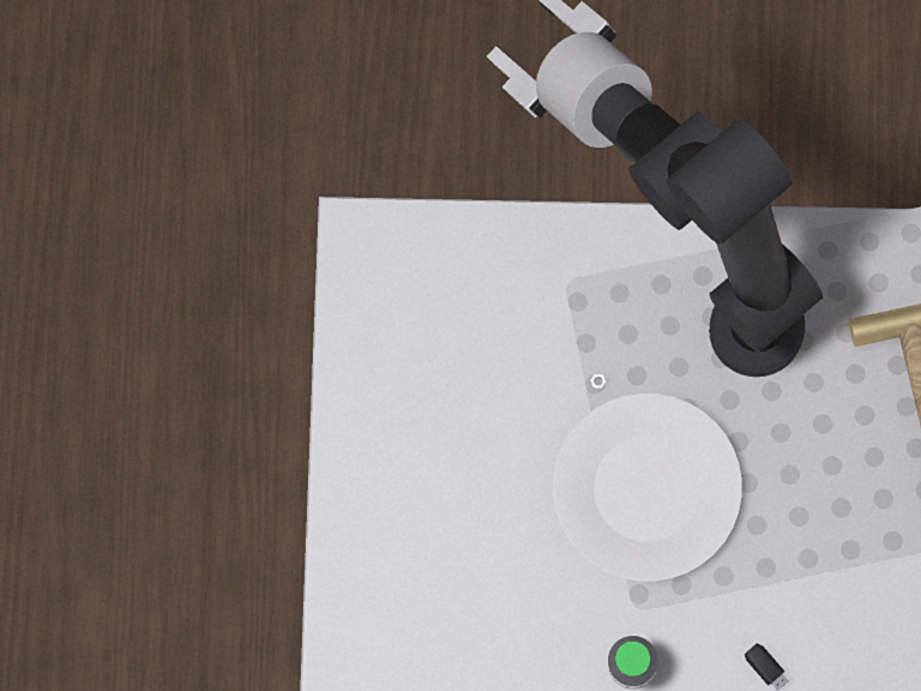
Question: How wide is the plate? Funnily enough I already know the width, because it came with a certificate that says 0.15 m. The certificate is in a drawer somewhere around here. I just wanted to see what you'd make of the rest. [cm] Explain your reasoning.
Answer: Real size ≈ 15.0 cm (as stated)
So the width is 15.0 cm.
